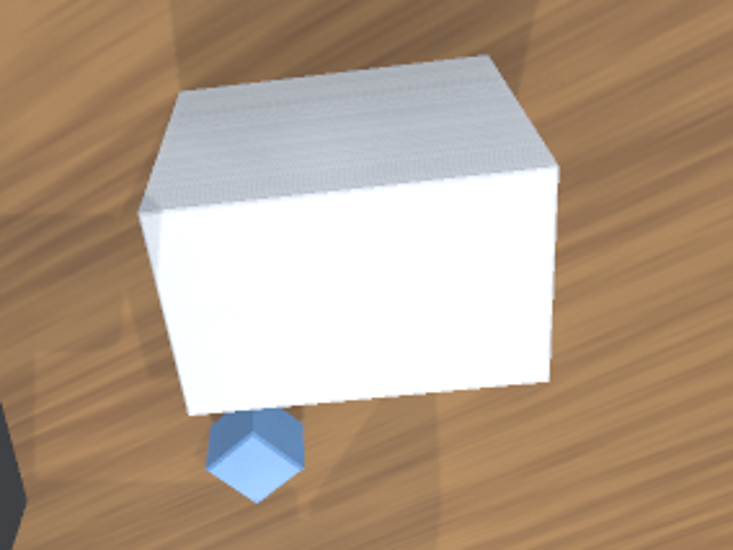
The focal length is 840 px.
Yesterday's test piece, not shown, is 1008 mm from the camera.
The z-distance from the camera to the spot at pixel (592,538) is 262 mm.
